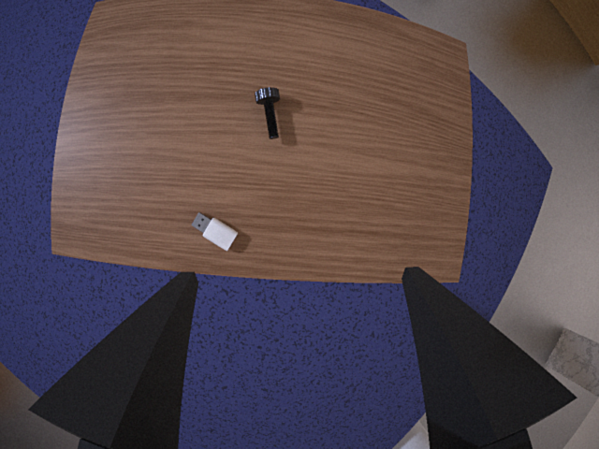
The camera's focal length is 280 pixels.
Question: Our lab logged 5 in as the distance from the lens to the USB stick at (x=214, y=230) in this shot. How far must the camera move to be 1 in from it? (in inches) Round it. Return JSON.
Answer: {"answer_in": 4}

